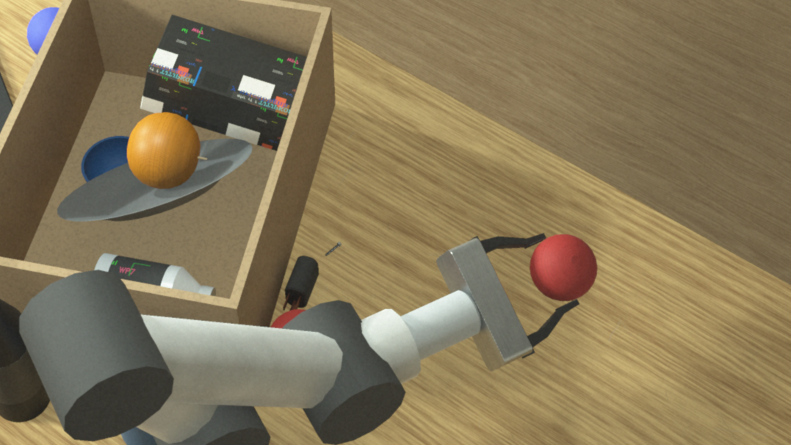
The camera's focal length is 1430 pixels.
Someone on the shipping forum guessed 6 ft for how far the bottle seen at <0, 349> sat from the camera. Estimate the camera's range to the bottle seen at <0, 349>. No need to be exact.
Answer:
4 ft.
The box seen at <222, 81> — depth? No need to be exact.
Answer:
5 ft.
